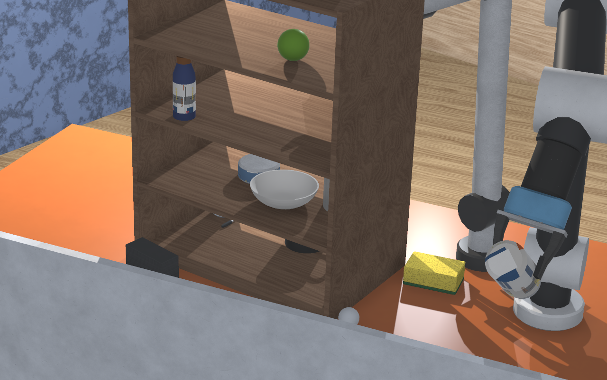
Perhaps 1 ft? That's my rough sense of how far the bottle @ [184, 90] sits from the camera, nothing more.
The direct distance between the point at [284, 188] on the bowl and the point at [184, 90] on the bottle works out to 0.9 ft.
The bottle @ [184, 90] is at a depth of 8.6 ft.
